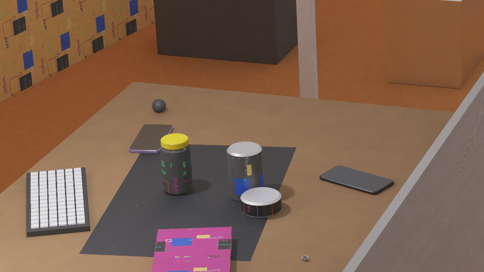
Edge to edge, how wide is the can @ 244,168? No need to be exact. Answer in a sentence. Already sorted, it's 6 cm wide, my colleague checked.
The width across the can @ 244,168 works out to 6 cm.

